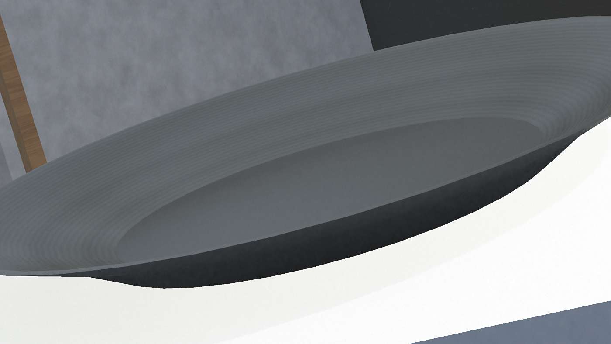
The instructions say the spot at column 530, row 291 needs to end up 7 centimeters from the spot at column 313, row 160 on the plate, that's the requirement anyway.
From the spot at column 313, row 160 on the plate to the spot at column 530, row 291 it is 18 centimeters.
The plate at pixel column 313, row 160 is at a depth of 62 centimeters.
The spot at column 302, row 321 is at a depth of 47 centimeters.
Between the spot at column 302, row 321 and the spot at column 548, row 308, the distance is 7 centimeters.
